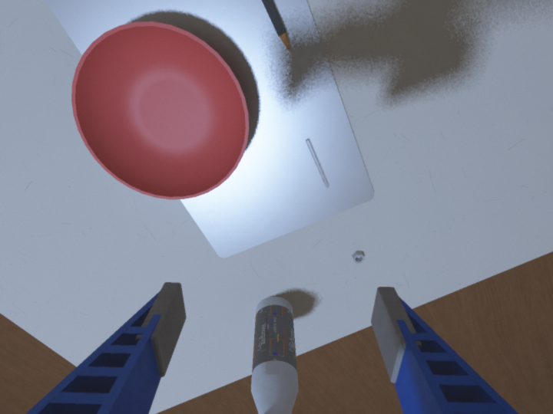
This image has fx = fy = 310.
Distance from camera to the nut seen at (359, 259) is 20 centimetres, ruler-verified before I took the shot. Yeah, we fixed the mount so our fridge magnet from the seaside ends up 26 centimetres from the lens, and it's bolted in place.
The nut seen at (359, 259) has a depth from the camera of 20 centimetres.
